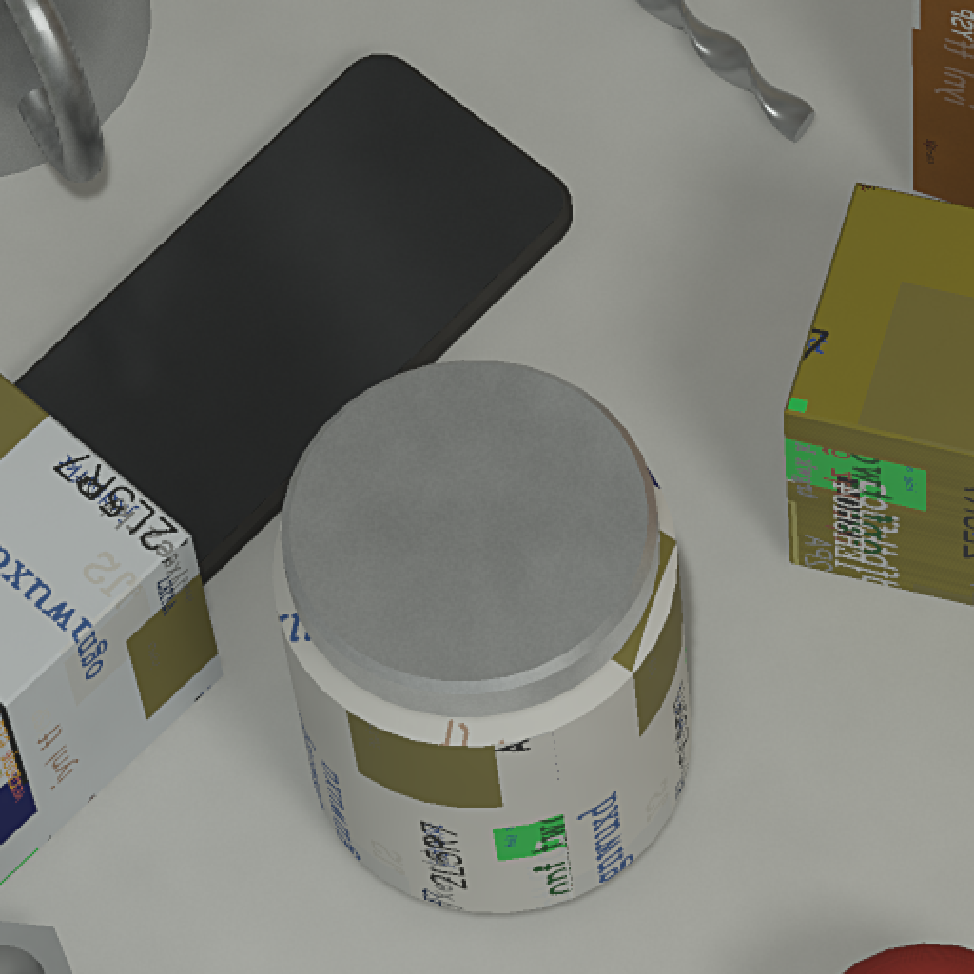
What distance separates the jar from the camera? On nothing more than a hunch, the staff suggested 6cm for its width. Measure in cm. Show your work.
Actual size ≈ 8.4 cm
Edges: (290, 664), (682, 608)
Size in pixels = √((682 - 290)² + (664 - 608)²) = 396 px
Focal length ≈ 6100 px
Distance from the camera = focal length × actual size / size in pixels = 6100 × 8.4 / 396 = 129.4 cm
